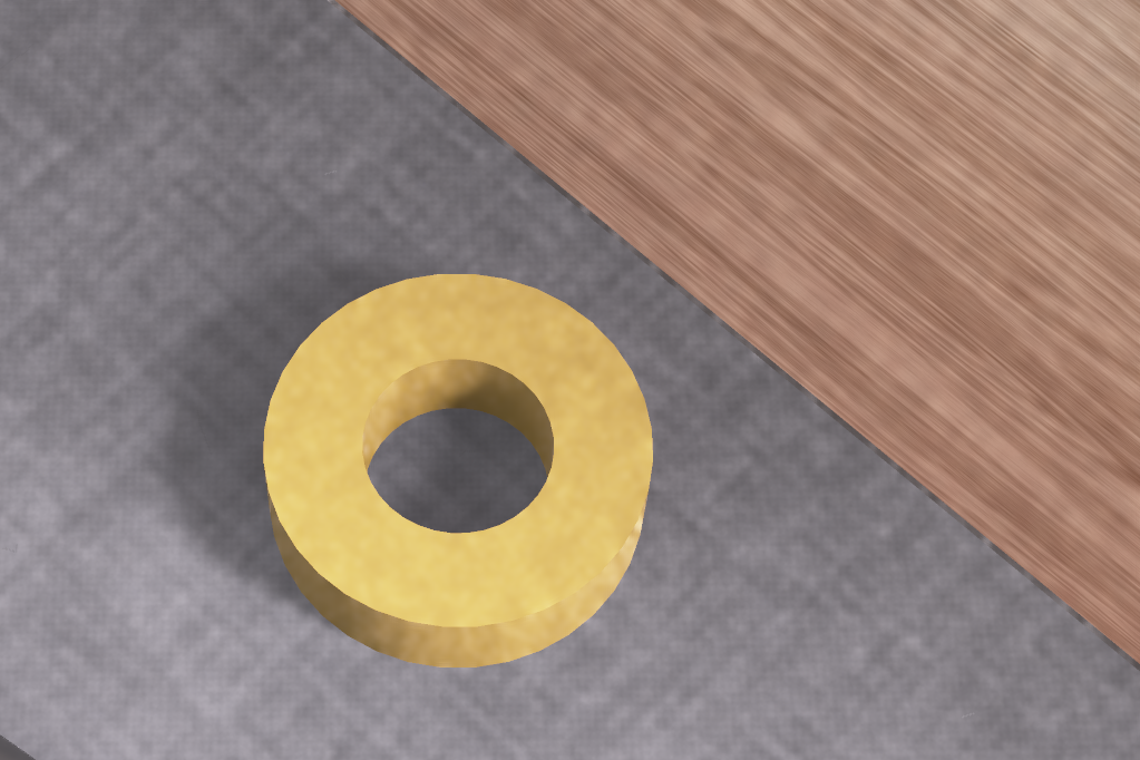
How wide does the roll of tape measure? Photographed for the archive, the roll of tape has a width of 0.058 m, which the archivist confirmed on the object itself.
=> 0.058 m.
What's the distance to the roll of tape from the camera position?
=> 0.413 m.
